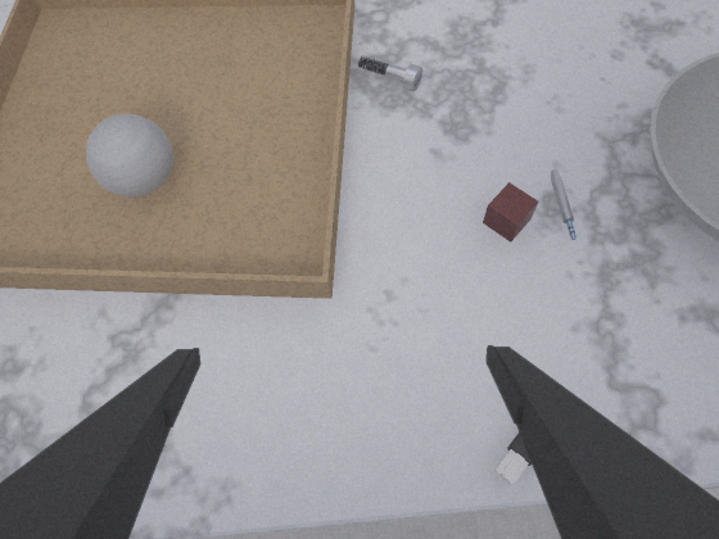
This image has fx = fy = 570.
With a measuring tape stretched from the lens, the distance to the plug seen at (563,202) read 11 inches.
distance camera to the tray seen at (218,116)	12 inches
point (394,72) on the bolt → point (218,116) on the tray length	4 inches
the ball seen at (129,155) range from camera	10 inches
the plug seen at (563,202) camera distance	11 inches
